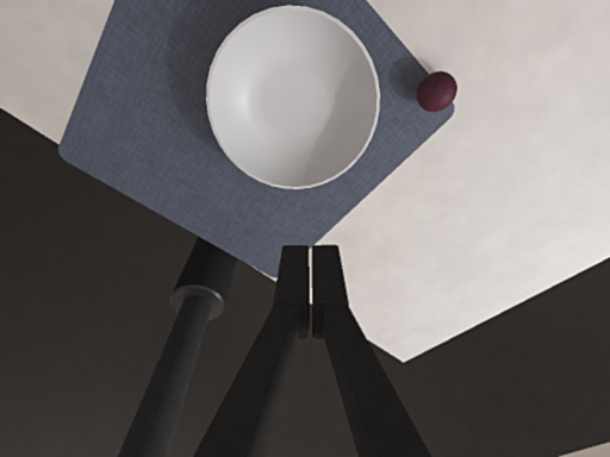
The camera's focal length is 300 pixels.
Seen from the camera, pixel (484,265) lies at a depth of 0.487 m.
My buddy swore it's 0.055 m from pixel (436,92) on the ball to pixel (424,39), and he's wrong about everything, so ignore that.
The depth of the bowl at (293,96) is 0.329 m.
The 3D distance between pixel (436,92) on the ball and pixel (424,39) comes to 0.058 m.
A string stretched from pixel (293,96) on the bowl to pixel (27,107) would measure 0.3 m.
